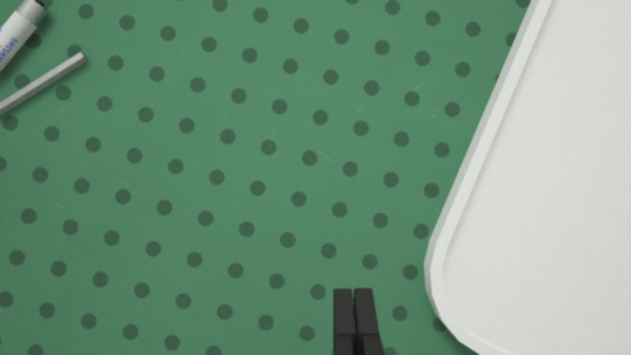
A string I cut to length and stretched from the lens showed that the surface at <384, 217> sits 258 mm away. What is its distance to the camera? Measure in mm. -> 258 mm
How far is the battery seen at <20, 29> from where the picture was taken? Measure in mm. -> Roughly 246 mm
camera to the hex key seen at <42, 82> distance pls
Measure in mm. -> Roughly 251 mm
